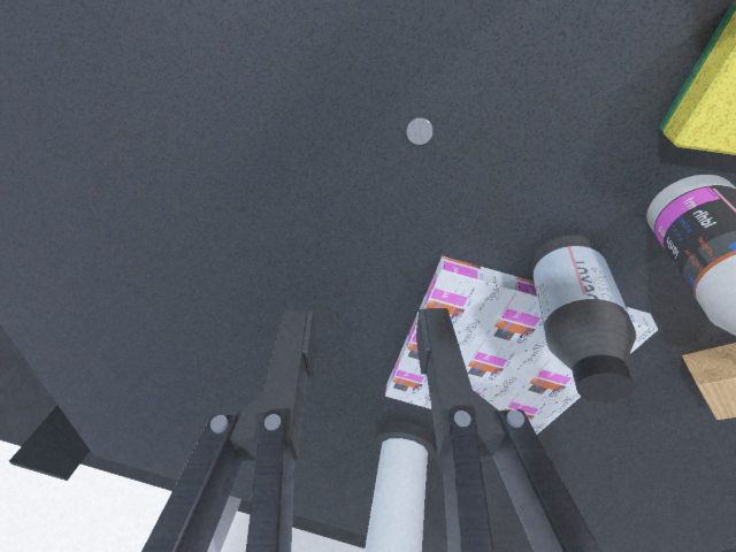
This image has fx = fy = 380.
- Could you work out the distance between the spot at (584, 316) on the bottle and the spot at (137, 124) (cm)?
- In the real scene, the spot at (584, 316) on the bottle and the spot at (137, 124) are separated by 36.1 centimetres, point to point.
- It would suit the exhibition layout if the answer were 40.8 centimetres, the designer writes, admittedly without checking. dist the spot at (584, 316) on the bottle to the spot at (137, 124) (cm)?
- The straight-line distance between the spot at (584, 316) on the bottle and the spot at (137, 124) is 36.1 centimetres.
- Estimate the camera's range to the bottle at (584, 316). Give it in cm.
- Seen from the camera, the bottle at (584, 316) lies at a depth of 23.7 centimetres.
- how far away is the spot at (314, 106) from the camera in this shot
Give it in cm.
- The camera is separated from the spot at (314, 106) by 26.9 centimetres.
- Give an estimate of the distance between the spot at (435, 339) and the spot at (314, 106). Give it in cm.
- The segment joining the spot at (435, 339) and the spot at (314, 106) has a length of 20.9 centimetres.
